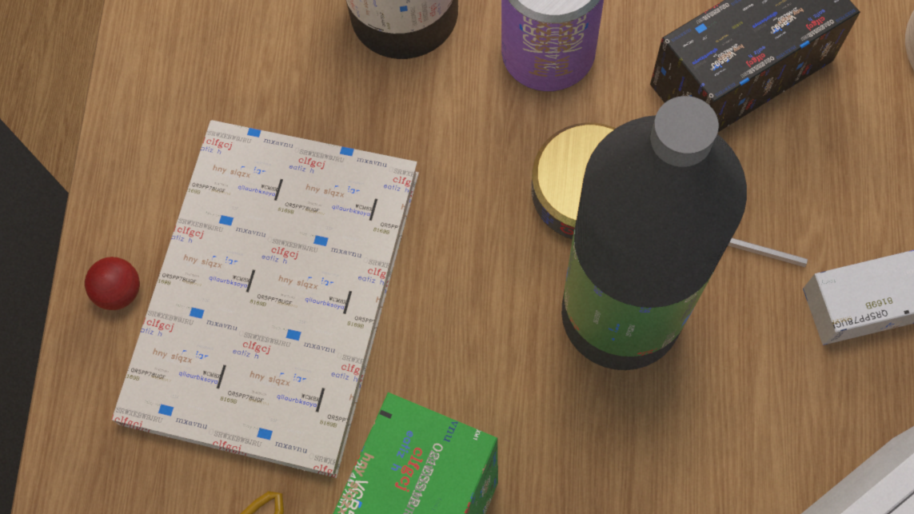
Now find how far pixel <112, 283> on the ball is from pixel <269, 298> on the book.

11.4 cm

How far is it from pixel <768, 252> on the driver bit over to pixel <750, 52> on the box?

14.5 cm

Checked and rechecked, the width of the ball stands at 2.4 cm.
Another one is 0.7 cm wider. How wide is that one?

3.1 cm

